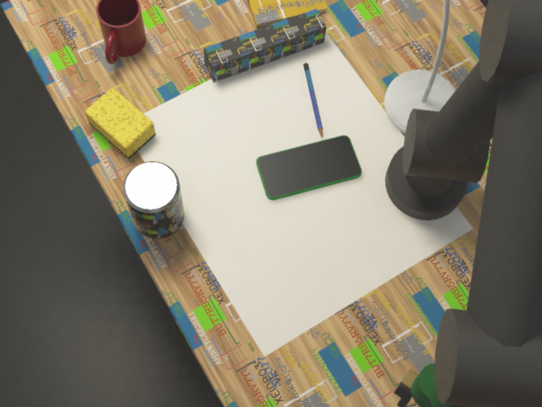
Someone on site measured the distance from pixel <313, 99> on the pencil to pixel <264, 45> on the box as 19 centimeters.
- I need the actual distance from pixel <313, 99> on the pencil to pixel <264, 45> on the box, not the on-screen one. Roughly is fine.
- 19 centimeters
